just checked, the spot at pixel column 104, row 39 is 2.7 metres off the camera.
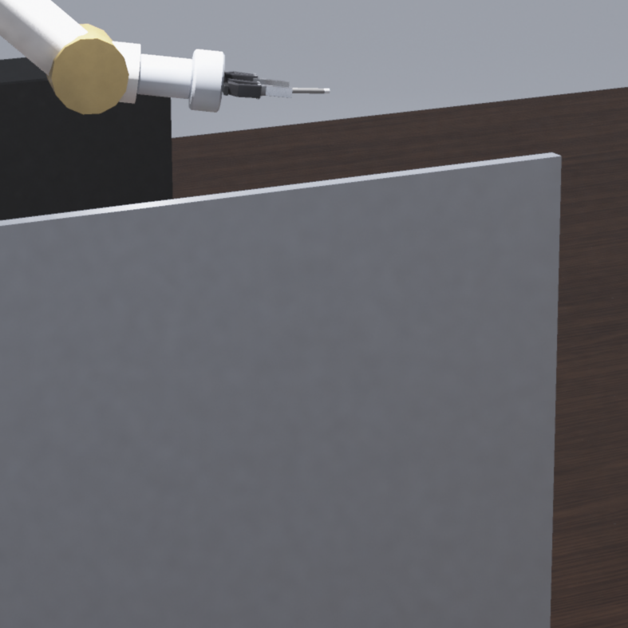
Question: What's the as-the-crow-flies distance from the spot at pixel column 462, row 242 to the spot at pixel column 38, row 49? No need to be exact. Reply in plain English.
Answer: The 3D distance between the spot at pixel column 462, row 242 and the spot at pixel column 38, row 49 comes to 0.6 metres.

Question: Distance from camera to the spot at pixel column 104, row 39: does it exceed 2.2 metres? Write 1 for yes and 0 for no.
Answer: 1

